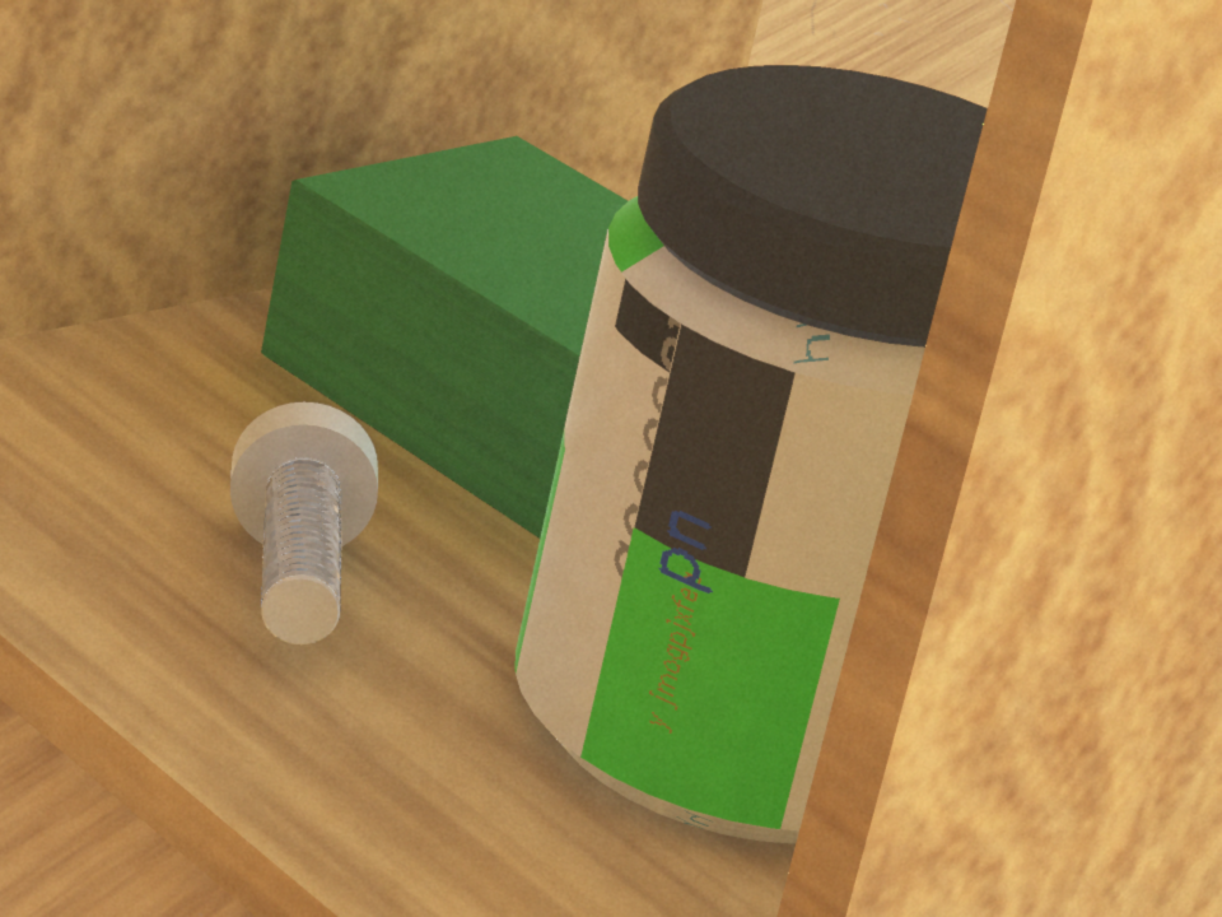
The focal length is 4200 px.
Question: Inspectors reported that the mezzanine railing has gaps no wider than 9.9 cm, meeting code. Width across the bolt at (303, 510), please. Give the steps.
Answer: Depth ≈ 65.1 cm
Endpoints: (241, 523), (367, 523)
Apparent size = 367 − 241 = 126 px
True size = depth × apparent size / focal length = 65.1 × 126 / 4200 = 2.0 cm
